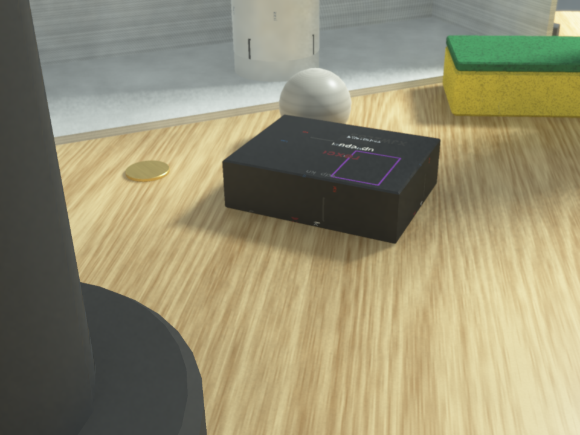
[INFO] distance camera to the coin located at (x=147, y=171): 402 millimetres
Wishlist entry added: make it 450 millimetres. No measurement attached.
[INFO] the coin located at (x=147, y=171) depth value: 402 millimetres
